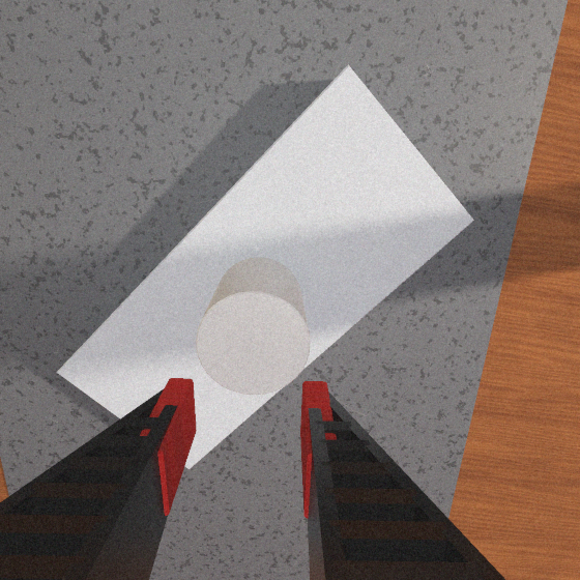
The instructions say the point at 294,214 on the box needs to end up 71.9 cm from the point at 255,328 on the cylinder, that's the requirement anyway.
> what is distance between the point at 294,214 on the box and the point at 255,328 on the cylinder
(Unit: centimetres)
6.7
